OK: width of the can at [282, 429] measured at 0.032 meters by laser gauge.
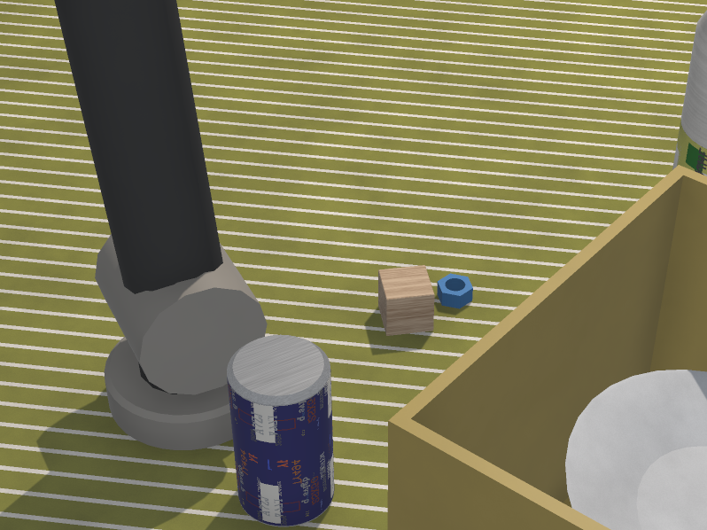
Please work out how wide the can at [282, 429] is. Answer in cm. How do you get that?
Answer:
True size ~ 3.2 cm (from the question)
So the width is 3.2 cm.
